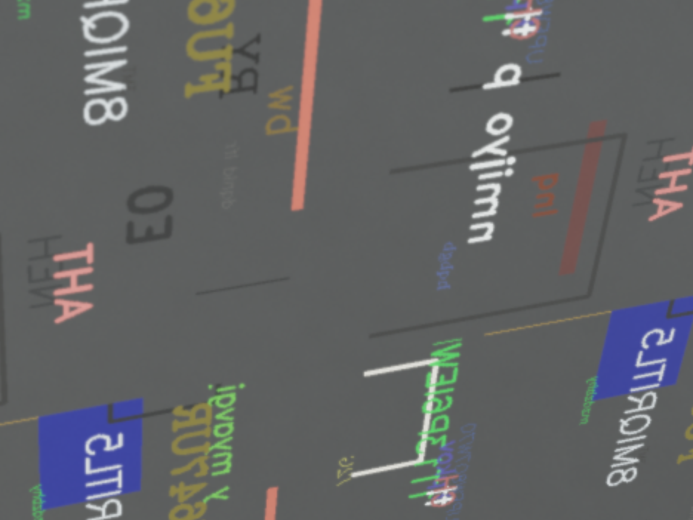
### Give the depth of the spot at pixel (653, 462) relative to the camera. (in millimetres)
348 mm.

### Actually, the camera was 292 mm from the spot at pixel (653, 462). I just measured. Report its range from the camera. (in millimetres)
292 mm.

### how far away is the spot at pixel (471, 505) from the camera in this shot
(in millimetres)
283 mm.

